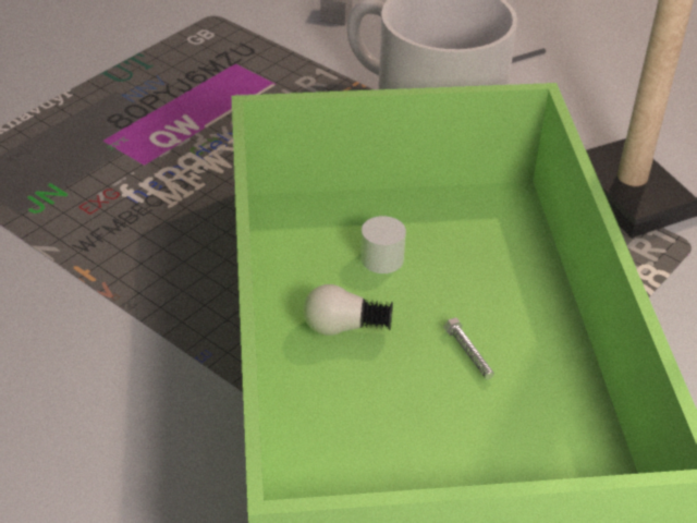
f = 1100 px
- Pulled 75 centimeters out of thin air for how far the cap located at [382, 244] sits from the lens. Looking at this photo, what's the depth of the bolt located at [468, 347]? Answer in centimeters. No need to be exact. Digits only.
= 60
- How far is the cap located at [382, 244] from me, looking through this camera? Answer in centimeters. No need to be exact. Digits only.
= 64
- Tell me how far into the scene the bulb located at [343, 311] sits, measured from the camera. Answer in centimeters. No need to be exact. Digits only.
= 60
